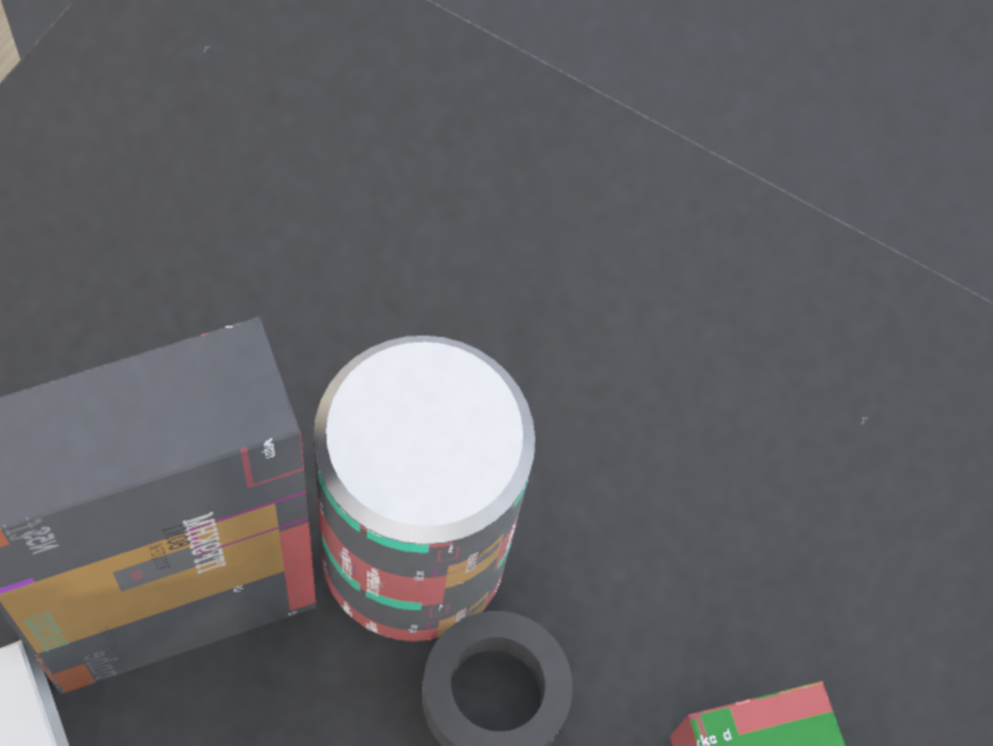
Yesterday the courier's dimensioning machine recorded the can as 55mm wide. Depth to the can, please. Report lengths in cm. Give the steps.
Physical span ≈ 5.5 cm (as stated)
Edge pixels: (317, 488), (524, 488)
Span in pixels = 524 - 317 = 207 px
Focal length ≈ 1680 px
Depth = focal length × physical span / span in pixels = 1680 × 5.5 / 207 = 44.6 cm
